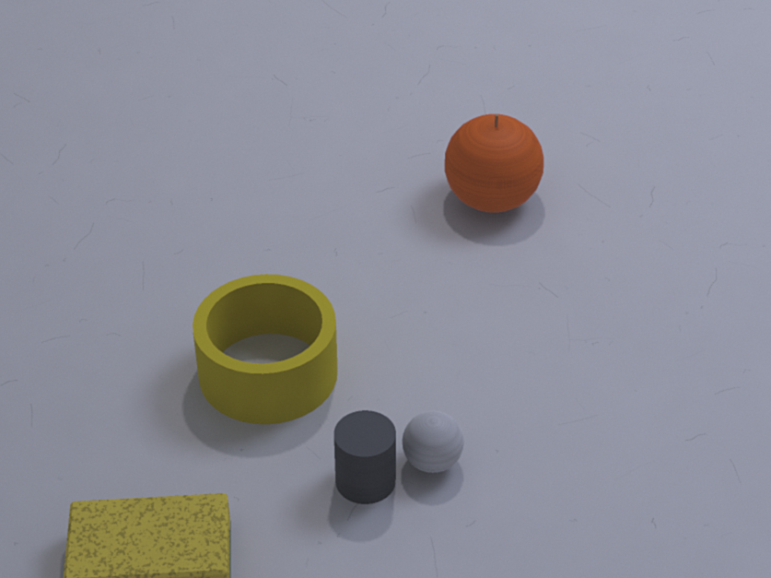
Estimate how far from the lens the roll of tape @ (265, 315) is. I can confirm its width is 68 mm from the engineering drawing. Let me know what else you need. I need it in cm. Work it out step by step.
Physical span = 6.8 cm (as stated)
Edge pixels: (196, 355), (336, 342)
Apparent span = √((336 - 196)² + (355 - 342)²) = 141 px
Focal length ≈ 1600 px
Depth = focal length × physical span / apparent span = 1600 × 6.8 / 141 = 77.2 cm
